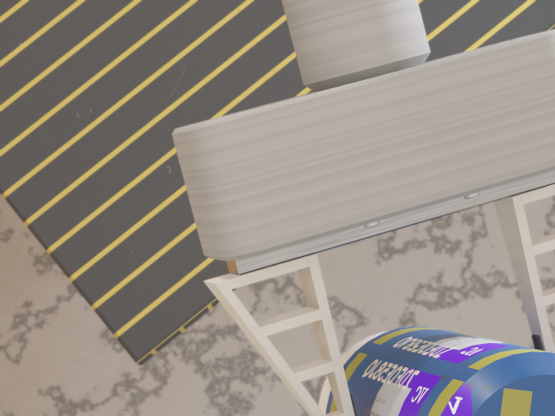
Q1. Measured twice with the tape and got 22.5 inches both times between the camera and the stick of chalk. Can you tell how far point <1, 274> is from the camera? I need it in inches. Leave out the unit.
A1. 64.7

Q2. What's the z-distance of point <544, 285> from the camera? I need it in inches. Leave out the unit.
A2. 64.6

